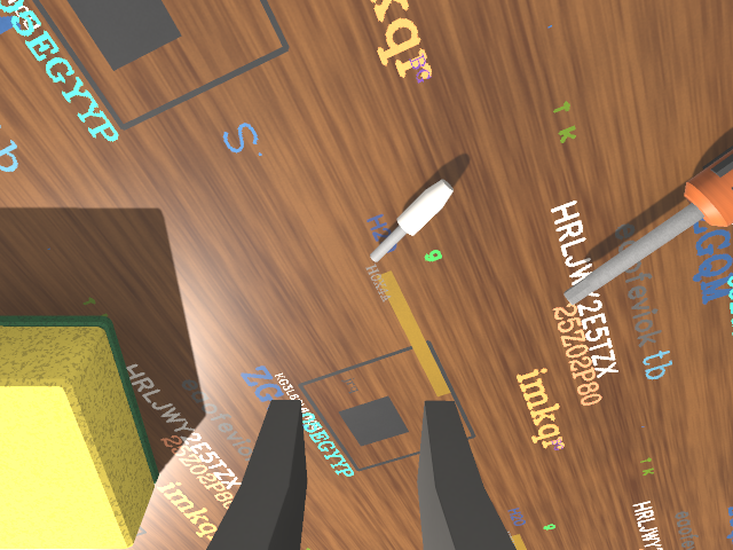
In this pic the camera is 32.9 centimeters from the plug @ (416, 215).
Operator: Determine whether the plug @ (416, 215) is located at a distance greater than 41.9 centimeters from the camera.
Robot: No.
